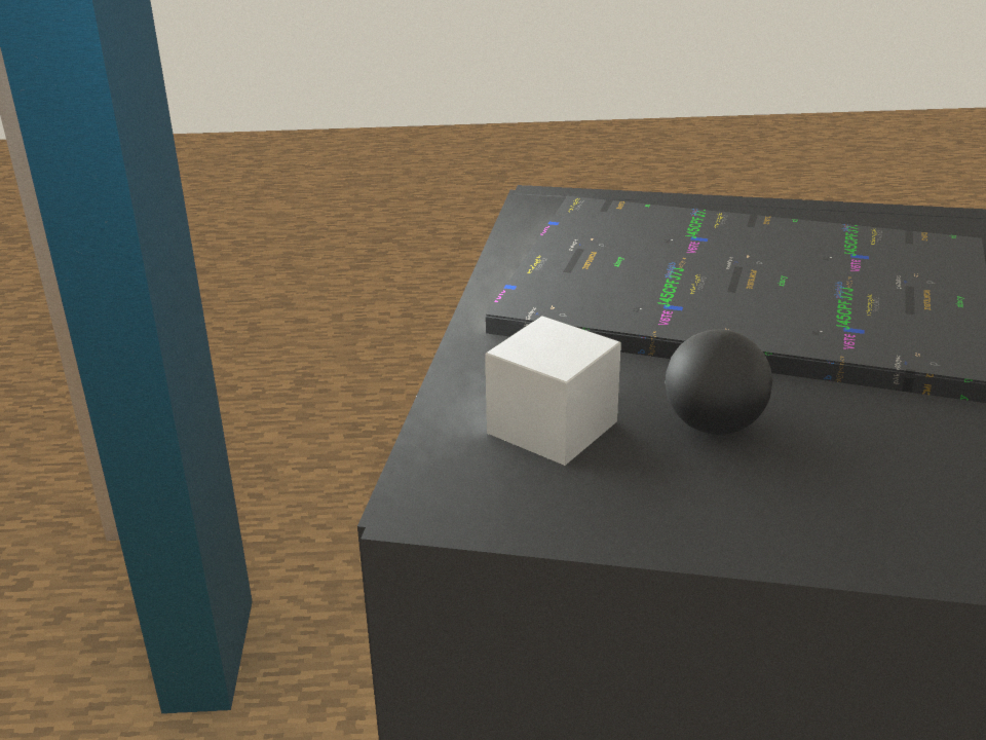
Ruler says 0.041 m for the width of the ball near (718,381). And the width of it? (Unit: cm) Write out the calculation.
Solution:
True size ≈ 4.1 cm, as given
No estimate is needed, so the answer is 4.1 cm.
